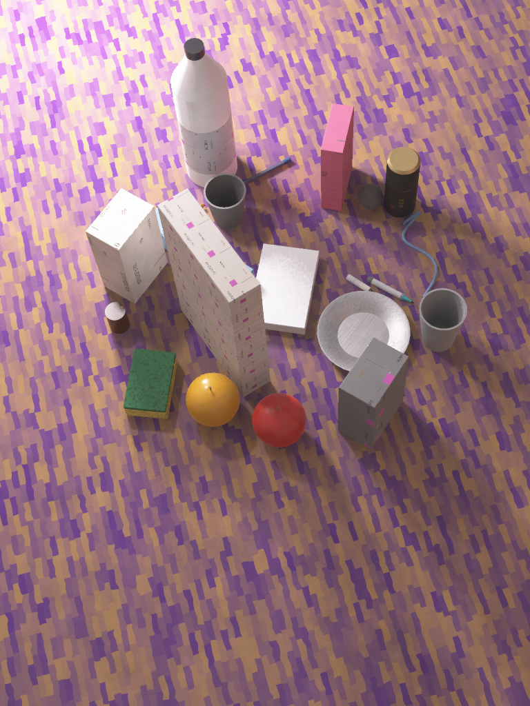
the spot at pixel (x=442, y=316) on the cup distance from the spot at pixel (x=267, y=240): 1.1 feet
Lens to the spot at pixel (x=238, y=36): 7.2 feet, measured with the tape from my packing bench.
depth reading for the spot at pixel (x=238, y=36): 7.2 feet
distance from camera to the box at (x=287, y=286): 6.3 feet
